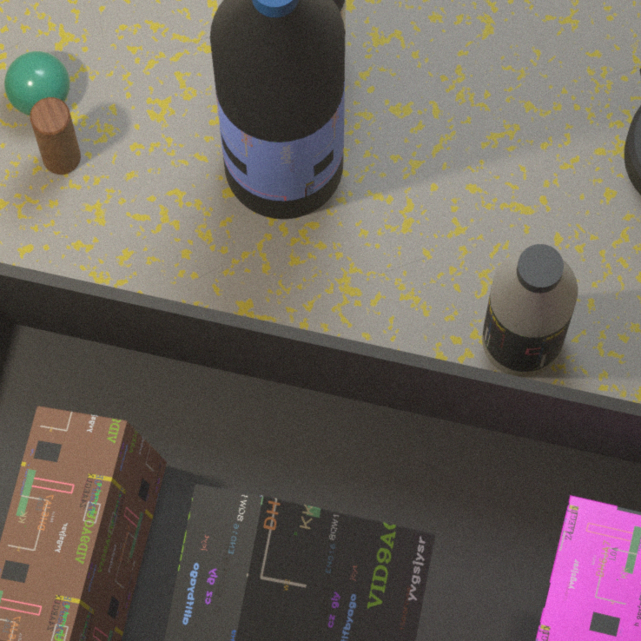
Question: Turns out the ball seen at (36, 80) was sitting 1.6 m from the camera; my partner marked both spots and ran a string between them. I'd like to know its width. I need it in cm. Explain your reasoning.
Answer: Distance ≈ 160.0 cm (your figure)
Endpoints: (6, 92), (65, 69)
Span in the image = √((65 − 6)² + (92 − 69)²) = 63 px
Focal length ≈ 2520 px
Real span = distance × span in the image / focal length = 160.0 × 63 / 2520 = 4.0 cm
